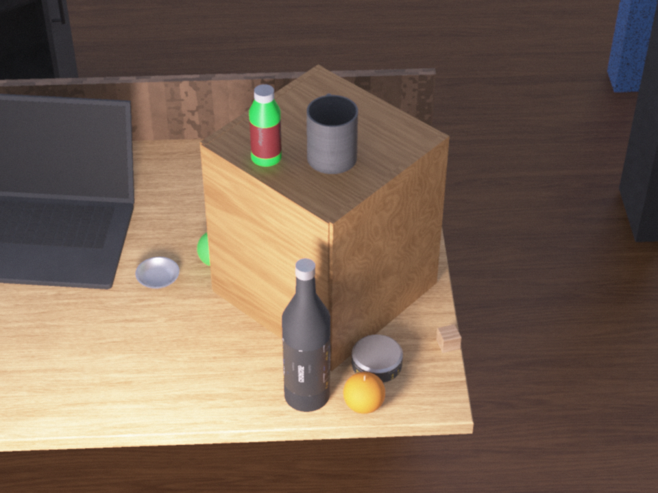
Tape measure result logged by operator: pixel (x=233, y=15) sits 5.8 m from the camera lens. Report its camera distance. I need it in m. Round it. 5.8 m
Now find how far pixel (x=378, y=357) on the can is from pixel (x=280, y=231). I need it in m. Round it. 0.4 m
